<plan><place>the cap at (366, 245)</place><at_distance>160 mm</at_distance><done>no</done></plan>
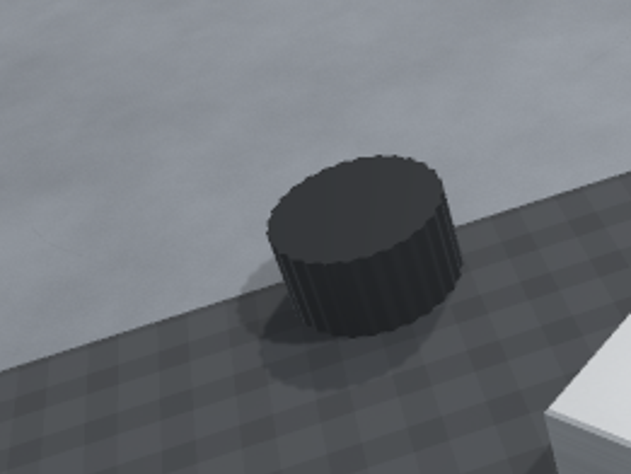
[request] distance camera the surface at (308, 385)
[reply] ~273 mm
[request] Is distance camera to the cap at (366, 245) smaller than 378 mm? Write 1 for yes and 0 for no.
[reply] 1
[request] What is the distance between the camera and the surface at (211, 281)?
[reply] ~316 mm
